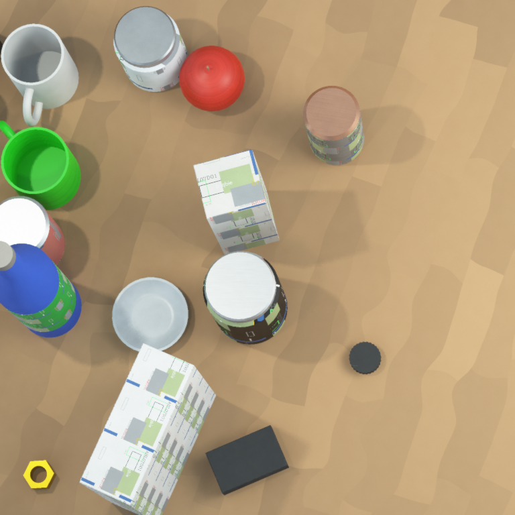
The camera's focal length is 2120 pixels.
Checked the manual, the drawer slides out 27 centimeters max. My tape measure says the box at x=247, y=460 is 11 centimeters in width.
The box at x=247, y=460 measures 11 centimeters across.
